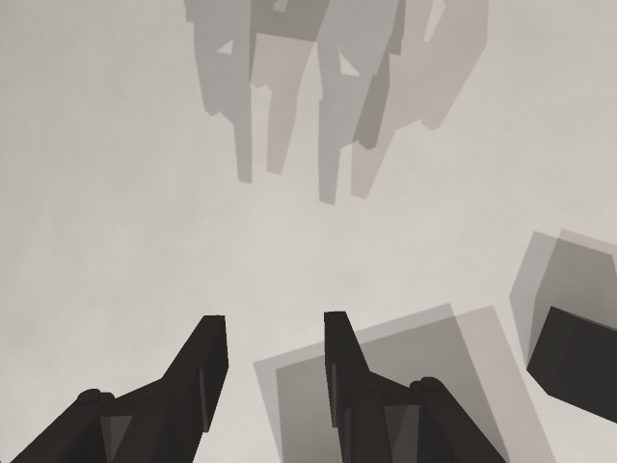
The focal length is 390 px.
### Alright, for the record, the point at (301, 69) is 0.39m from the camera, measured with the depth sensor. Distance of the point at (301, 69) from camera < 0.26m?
no

